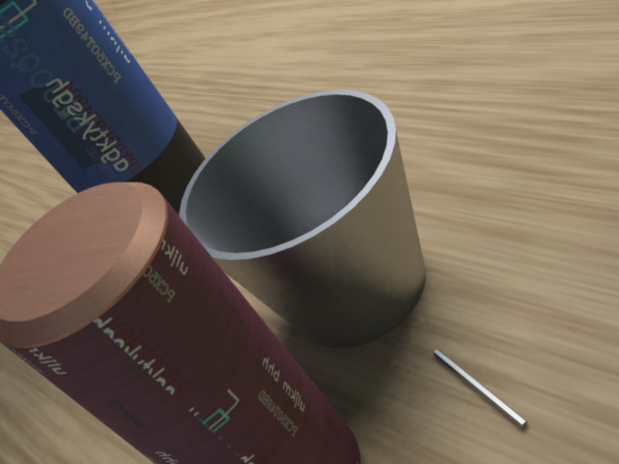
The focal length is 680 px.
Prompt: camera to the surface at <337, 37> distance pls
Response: 48 centimeters

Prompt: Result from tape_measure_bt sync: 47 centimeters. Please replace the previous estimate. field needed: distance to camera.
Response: 47 centimeters

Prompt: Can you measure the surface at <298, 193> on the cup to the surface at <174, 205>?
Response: 12 centimeters

